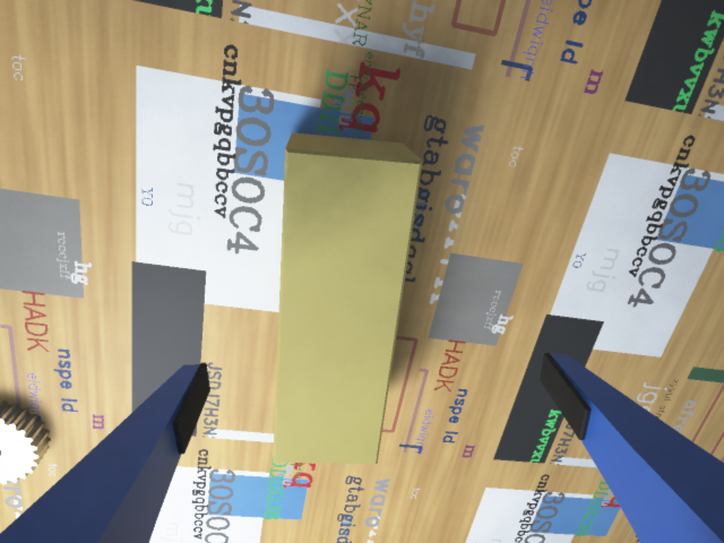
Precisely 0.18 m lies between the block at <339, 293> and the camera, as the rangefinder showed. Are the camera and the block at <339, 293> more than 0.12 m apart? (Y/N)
Y
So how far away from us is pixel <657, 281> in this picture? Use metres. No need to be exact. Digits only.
0.24
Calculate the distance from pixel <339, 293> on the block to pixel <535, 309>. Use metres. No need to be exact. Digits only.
0.12
